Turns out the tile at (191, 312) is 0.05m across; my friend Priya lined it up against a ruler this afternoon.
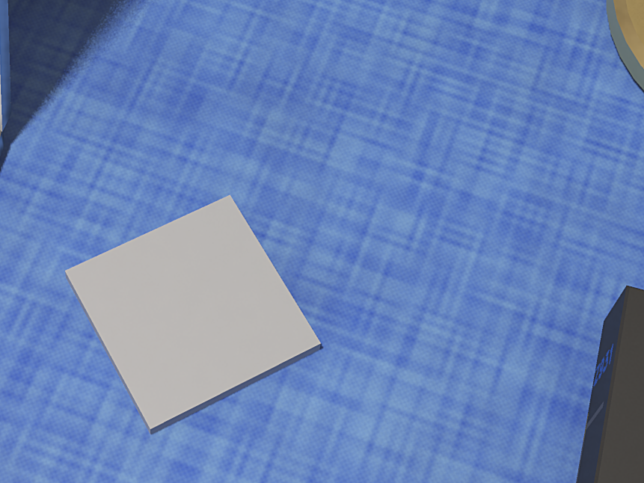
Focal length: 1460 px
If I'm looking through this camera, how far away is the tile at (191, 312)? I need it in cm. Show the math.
Physical size ≈ 5.0 cm (from the question)
Endpoints: (106, 353), (275, 268)
Size in the image = sqrt((275 - 106)^2 + (353 - 268)^2) = 189 px
Distance from the camera = focal length * physical size / size in the image = 1460 * 5.0 / 189 = 38.6 cm
